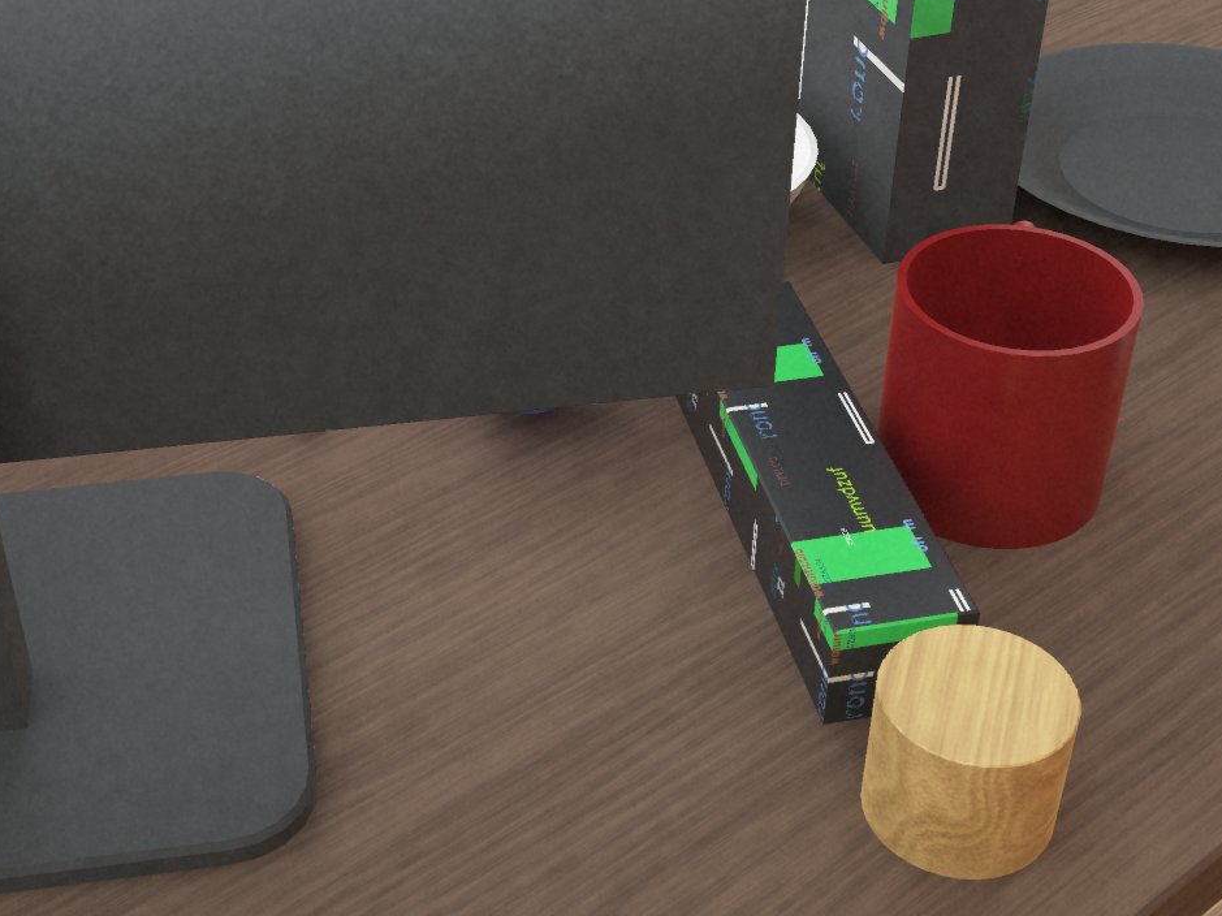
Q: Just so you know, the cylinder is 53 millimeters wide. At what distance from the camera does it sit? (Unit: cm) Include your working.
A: Real size ≈ 5.3 cm (given)
Endpoints: (868, 738), (1068, 766)
Apparent size = √((1068 − 868)² + (766 − 738)²) = 202 px
Focal length ≈ 1920 px
Depth = focal length × real size / apparent size = 1920 × 5.3 / 202 = 50.4 cm
